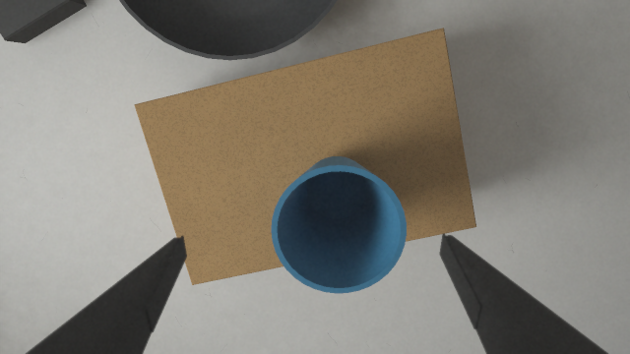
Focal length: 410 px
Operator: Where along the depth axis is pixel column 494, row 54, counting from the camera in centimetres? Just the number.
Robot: 33.9
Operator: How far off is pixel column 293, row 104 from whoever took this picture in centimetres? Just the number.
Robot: 28
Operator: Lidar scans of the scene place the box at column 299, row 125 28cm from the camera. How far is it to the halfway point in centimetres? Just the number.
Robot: 14
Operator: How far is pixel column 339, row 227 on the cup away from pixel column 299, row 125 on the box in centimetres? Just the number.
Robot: 7.4
